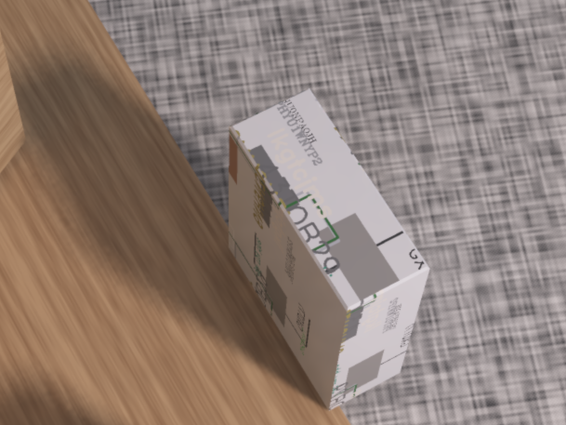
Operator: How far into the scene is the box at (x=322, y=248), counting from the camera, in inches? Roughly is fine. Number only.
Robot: 18
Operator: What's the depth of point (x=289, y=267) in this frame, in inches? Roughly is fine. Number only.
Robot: 19
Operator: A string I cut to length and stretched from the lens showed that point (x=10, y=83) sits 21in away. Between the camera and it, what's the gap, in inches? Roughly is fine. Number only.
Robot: 21
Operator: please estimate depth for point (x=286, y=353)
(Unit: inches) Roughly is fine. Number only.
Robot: 21
